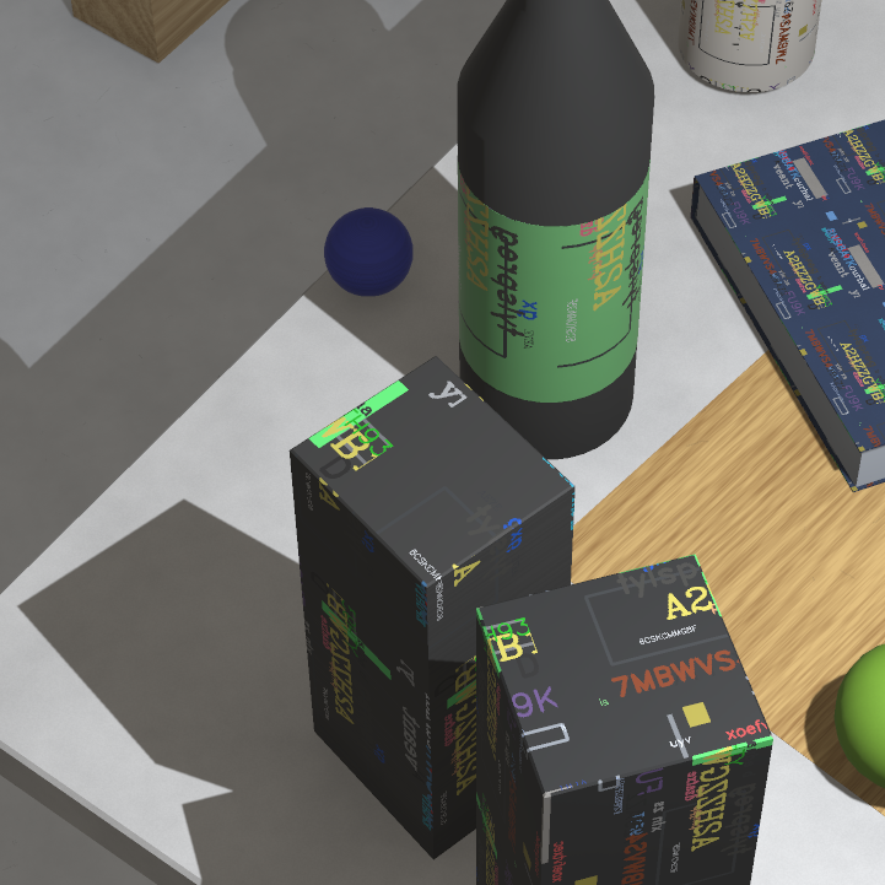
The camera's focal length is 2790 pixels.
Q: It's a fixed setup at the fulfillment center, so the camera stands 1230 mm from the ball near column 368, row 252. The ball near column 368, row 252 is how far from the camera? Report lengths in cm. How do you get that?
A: Distance from the camera = 123.0 cm (given)
There's nothing to calculate: the depth is 123.0 cm.
